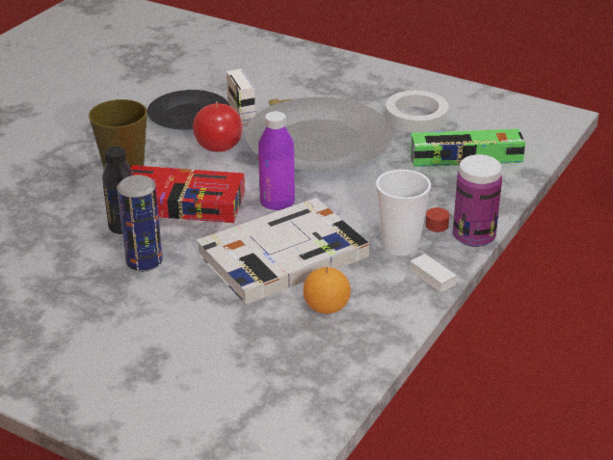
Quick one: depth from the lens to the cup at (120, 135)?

~5.9 feet

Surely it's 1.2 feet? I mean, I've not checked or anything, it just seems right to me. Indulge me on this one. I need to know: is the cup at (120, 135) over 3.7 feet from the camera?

yes

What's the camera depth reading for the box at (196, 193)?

~5.7 feet

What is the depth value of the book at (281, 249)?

~5.4 feet

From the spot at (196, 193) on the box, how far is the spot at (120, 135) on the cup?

~0.5 feet

